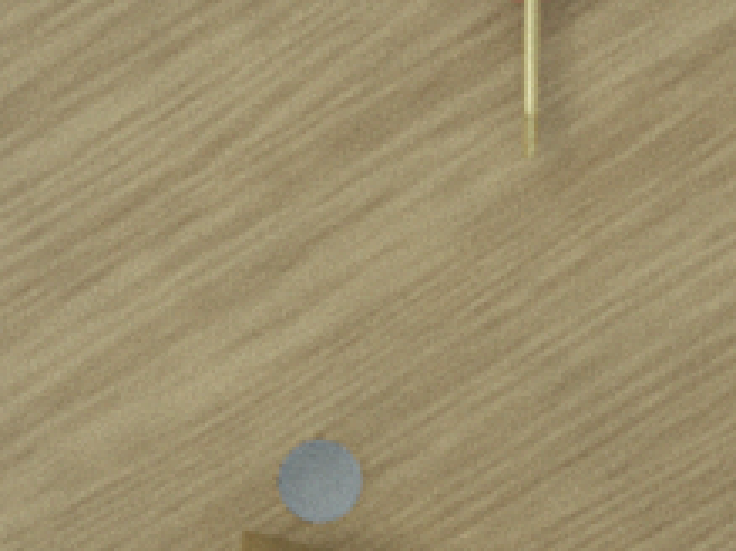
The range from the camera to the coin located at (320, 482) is 0.294 metres.
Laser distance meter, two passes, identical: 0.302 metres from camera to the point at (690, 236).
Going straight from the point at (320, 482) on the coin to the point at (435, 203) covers 0.073 metres.
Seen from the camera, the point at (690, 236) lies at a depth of 0.302 metres.
